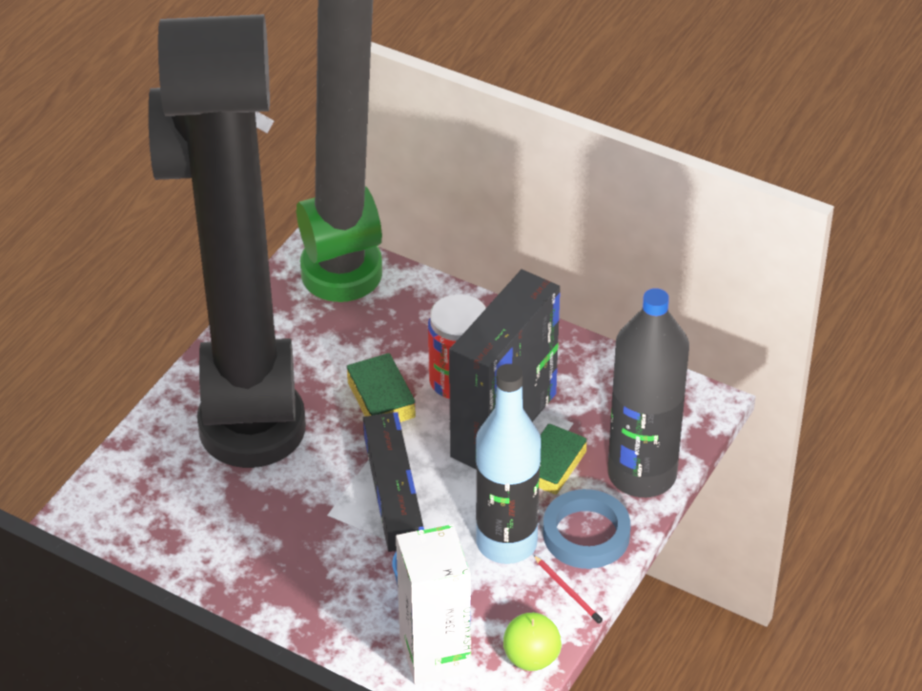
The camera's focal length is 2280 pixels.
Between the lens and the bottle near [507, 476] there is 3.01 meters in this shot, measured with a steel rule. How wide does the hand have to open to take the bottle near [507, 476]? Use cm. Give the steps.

Distance from the camera = 301.0 cm, as given
Edges: (476, 463), (539, 463)
Apparent size = 539 - 476 = 63 px
Actual size = distance from the camera × apparent size / focal length = 301.0 × 63 / 2280 = 8.3 cm
